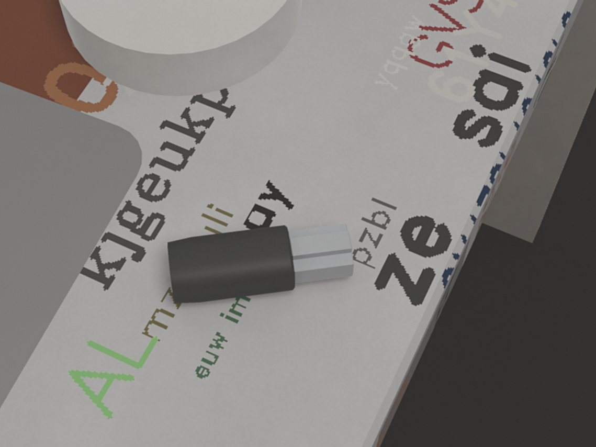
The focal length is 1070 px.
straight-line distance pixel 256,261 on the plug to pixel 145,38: 7.2 centimetres
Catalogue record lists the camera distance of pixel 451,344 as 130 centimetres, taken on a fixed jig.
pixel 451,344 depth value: 130 centimetres
